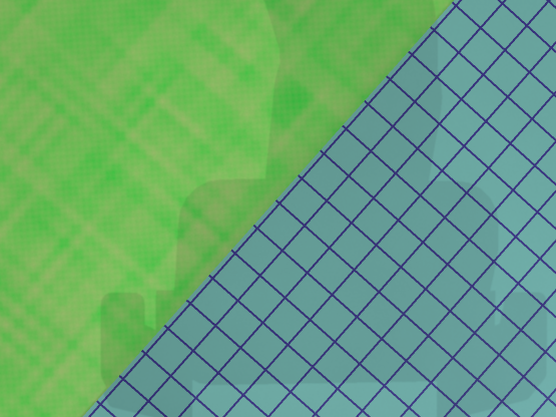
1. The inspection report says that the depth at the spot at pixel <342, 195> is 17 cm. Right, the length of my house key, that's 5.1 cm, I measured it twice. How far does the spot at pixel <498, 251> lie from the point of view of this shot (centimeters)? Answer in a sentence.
The range from the camera to the spot at pixel <498, 251> is 17 cm.
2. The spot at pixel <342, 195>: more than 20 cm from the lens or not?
no
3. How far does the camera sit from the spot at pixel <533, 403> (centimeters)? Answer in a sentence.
The camera is separated from the spot at pixel <533, 403> by 17 cm.
